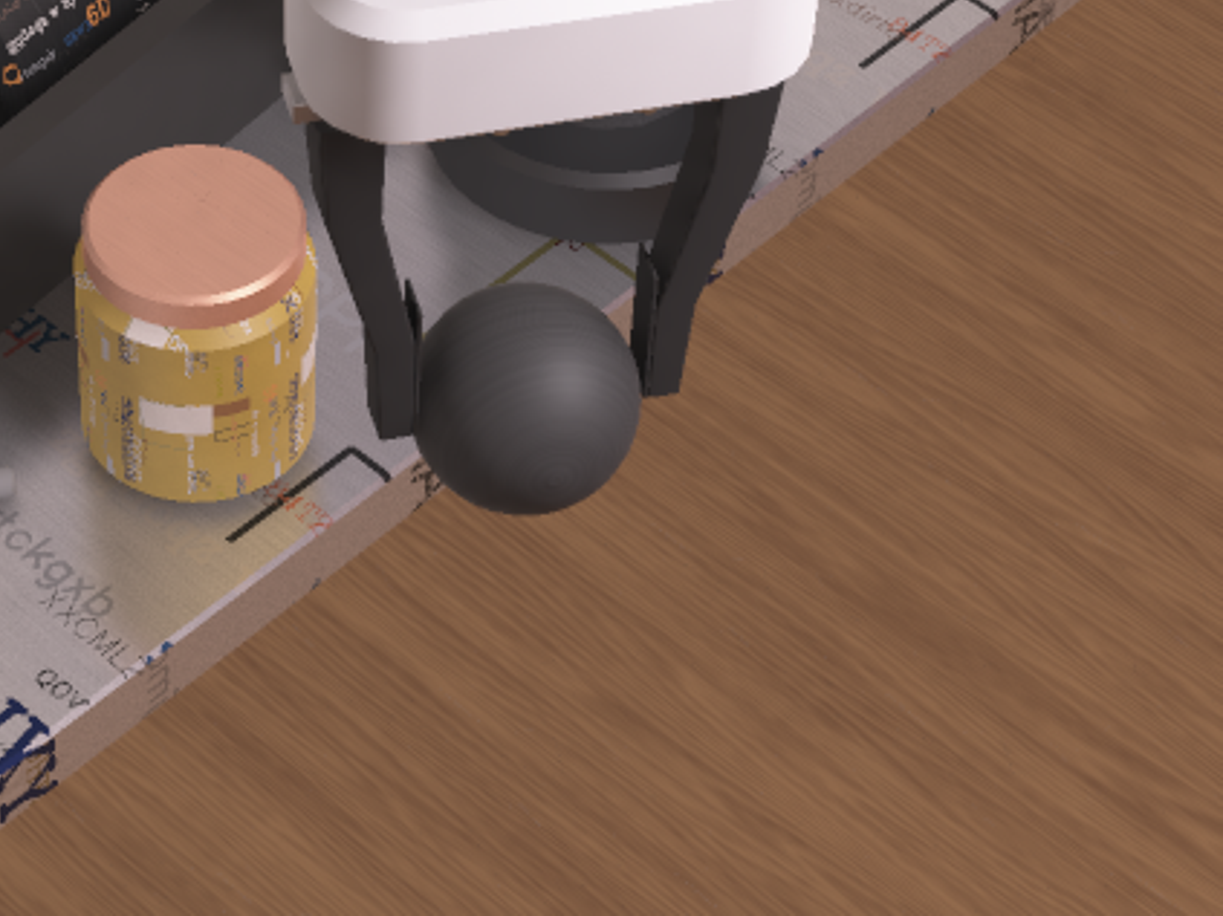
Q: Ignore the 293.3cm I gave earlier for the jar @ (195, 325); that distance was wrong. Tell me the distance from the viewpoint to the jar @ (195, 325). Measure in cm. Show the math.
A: Physical span ≈ 11.8 cm
Edges: (195, 145), (195, 501)
Apparent span = 501 - 145 = 356 px
Focal length ≈ 4310 px
Depth = focal length · physical span / apparent span = 4310 · 11.8 / 356 = 142.9 cm
